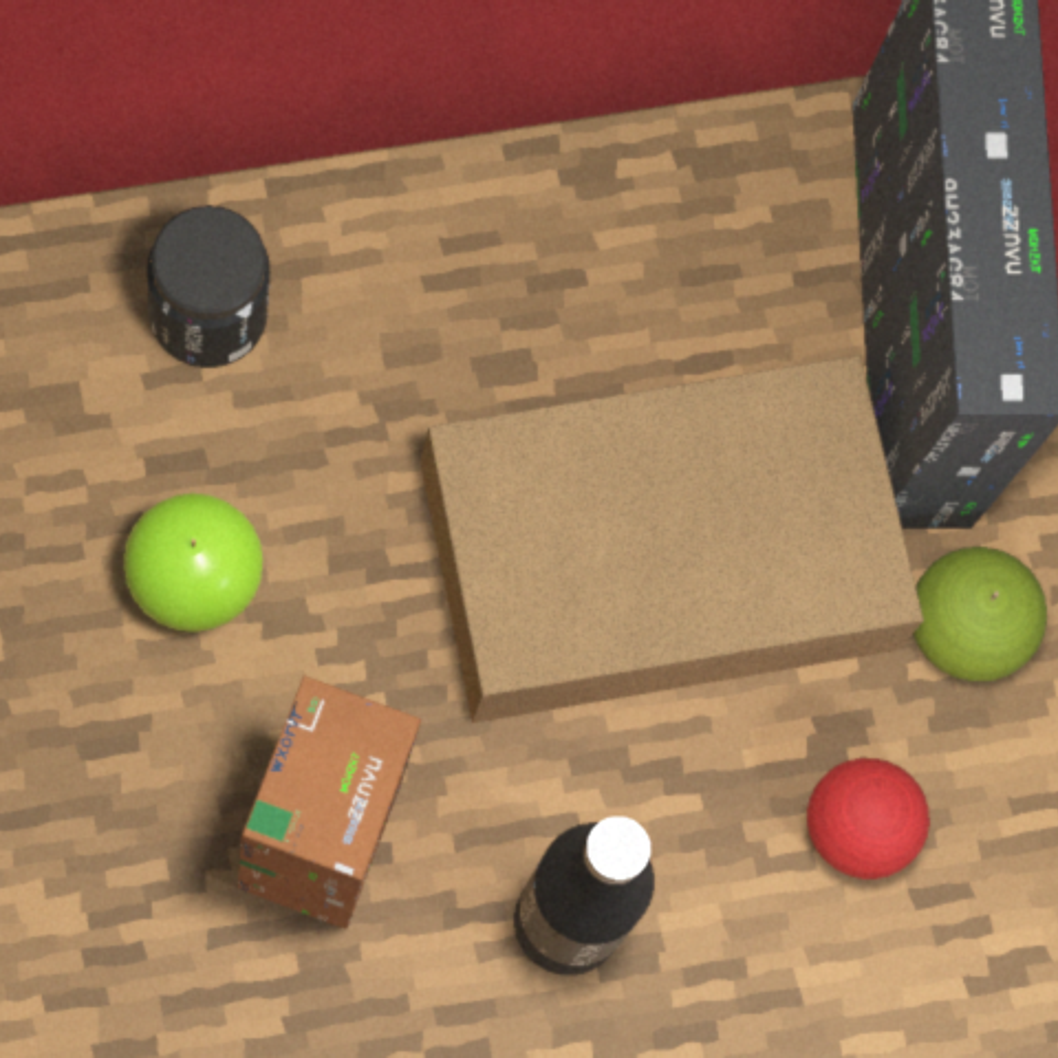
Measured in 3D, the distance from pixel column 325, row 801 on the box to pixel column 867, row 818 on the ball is 0.31 meters.
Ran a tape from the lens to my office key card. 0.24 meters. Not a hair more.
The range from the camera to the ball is 1.81 meters.
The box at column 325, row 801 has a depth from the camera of 1.71 meters.
